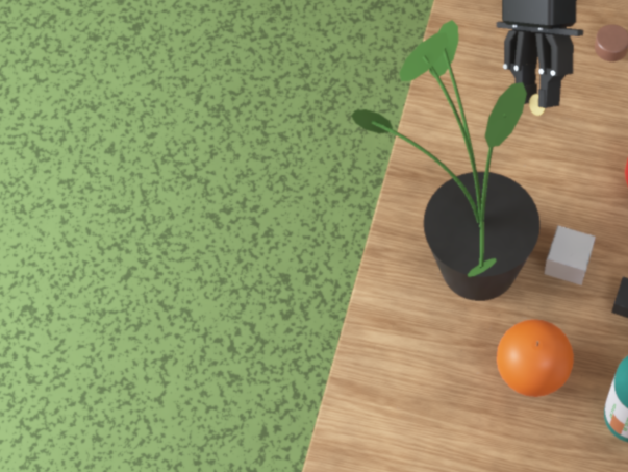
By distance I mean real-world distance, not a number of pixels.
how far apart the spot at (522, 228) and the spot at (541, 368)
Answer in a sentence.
Going straight from the spot at (522, 228) to the spot at (541, 368) covers 0.14 m.
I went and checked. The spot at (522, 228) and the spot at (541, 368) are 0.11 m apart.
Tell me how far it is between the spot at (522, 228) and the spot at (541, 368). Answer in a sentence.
The vector from the spot at (522, 228) to the spot at (541, 368) has a length of 0.11 m.
